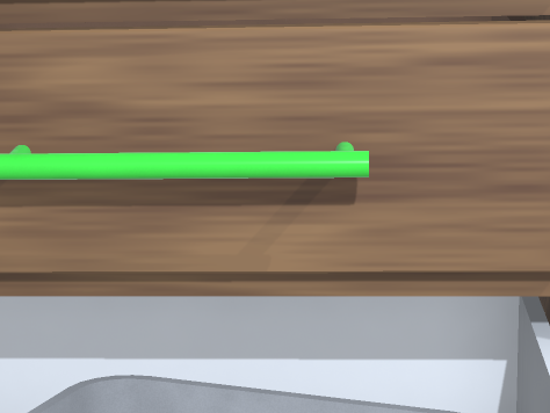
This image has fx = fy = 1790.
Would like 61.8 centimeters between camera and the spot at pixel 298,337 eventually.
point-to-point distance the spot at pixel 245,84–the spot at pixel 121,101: 5.4 centimeters
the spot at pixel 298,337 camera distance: 90.1 centimeters
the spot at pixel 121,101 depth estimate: 77.2 centimeters
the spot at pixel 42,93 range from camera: 77.2 centimeters
